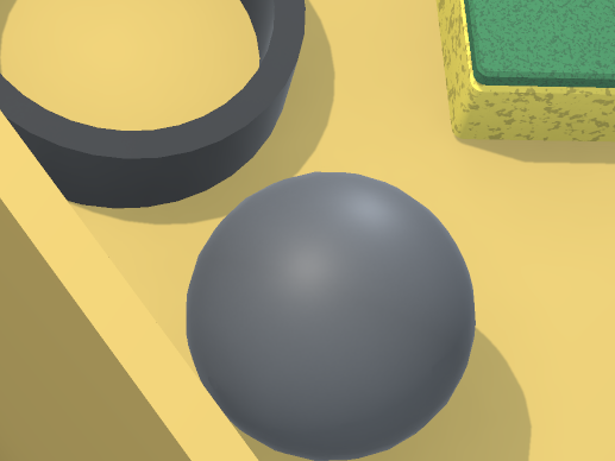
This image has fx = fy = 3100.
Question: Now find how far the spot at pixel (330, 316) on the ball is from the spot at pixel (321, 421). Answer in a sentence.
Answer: It comes to 2.5 cm.

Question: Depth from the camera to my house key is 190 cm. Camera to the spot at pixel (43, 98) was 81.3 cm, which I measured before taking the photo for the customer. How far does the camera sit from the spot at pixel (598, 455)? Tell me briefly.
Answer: 78.8 cm from the camera.

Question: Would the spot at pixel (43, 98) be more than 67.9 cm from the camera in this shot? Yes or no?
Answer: yes

